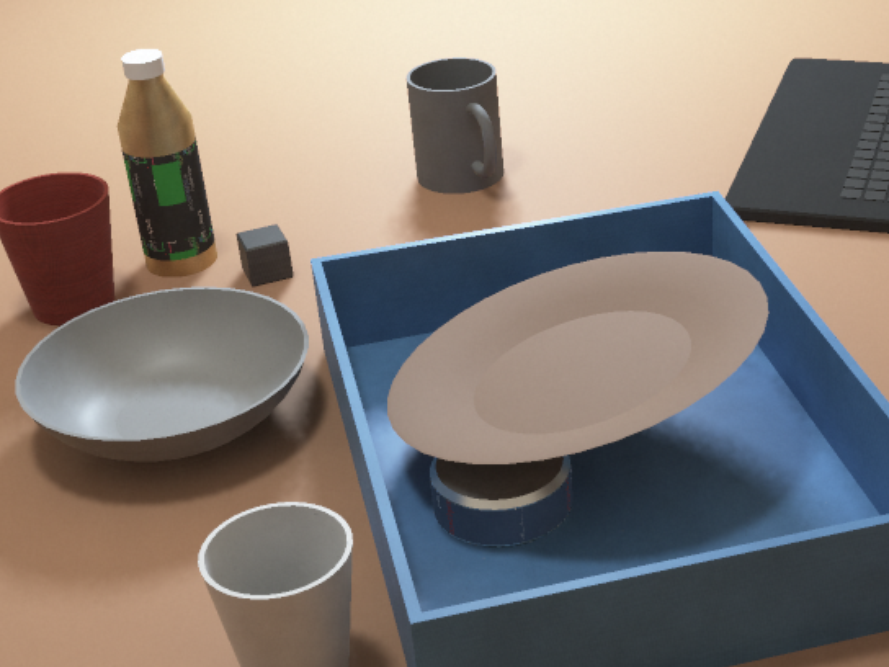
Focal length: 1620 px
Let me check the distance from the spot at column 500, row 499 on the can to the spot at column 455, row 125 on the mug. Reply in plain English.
Roughly 48.9 centimetres.
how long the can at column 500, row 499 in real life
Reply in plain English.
About 8.2 centimetres.
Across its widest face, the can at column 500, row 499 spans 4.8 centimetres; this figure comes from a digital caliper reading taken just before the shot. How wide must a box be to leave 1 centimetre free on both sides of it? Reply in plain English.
It works out to 6.8 centimetres.
